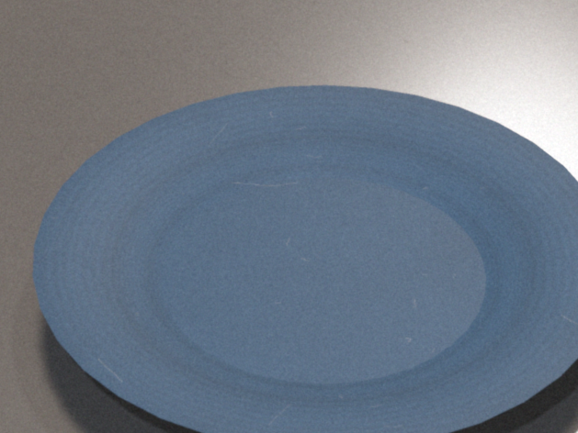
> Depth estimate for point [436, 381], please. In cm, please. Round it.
64
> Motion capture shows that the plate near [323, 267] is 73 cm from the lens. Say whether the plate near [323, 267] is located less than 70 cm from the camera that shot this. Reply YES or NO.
NO
